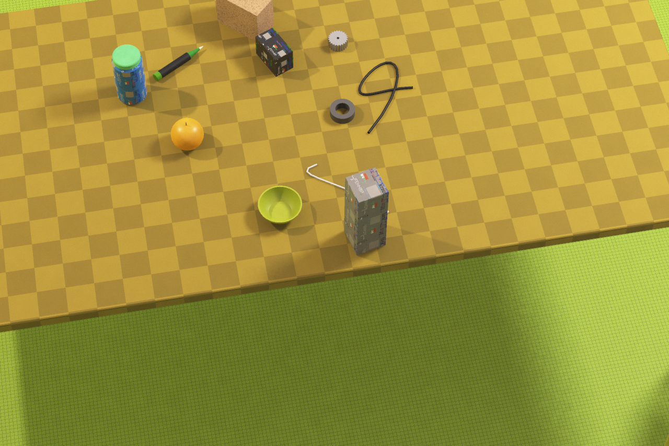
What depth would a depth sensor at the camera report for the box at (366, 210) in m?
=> 3.3 m
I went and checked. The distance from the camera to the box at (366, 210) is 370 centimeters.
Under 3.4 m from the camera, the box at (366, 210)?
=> no
